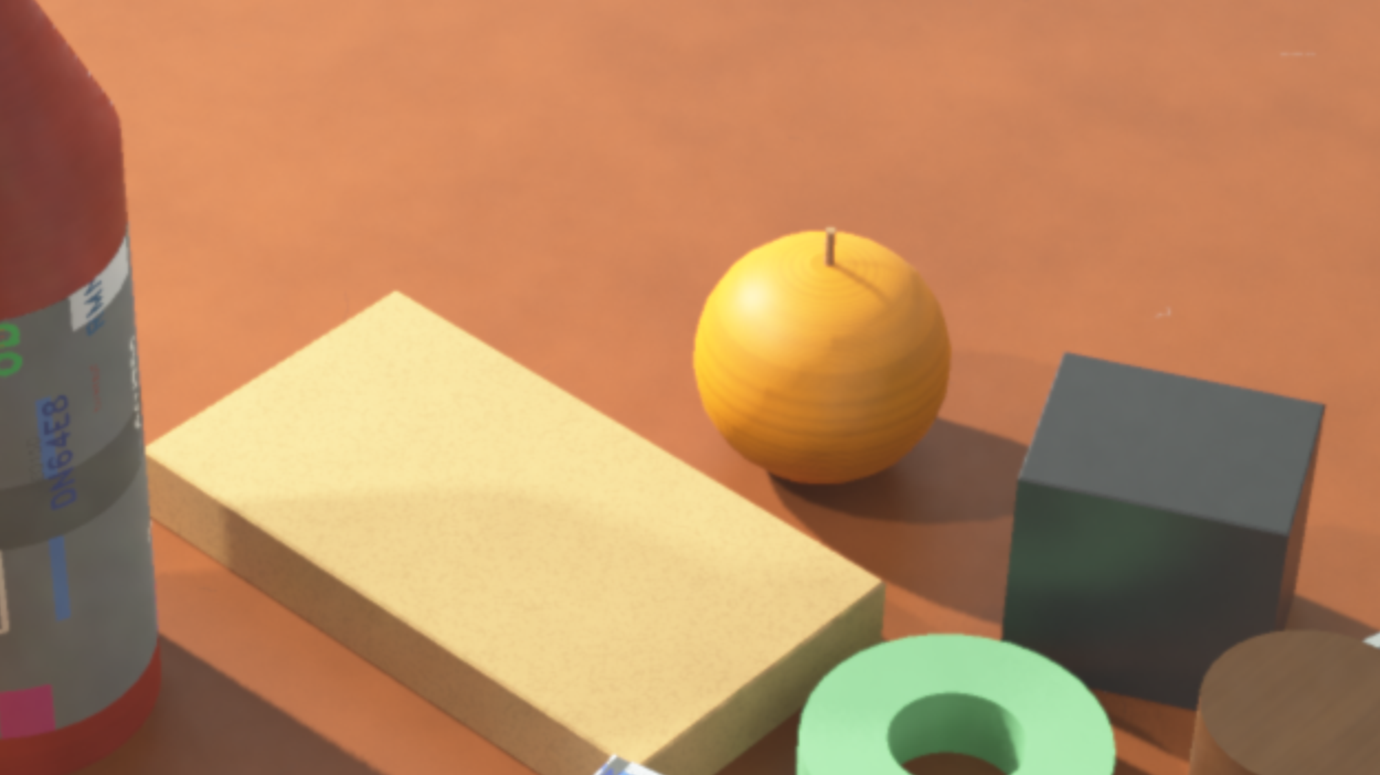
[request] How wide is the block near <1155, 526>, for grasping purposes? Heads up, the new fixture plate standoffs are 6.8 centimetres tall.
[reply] 6.6 centimetres
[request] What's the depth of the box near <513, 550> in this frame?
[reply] 98.2 centimetres
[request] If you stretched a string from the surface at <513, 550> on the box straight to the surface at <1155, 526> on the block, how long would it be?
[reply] 15.2 centimetres
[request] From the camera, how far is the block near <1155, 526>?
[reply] 94.6 centimetres
